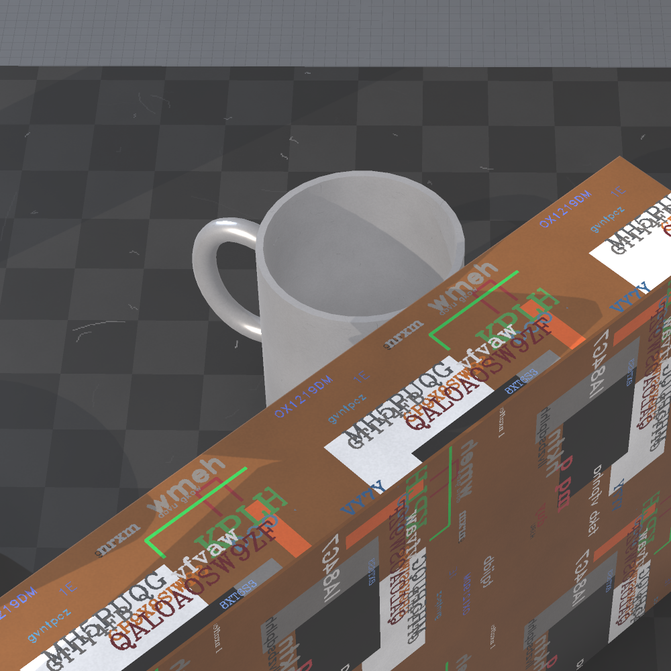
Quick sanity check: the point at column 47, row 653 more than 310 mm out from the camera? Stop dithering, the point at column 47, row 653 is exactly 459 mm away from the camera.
Yes.

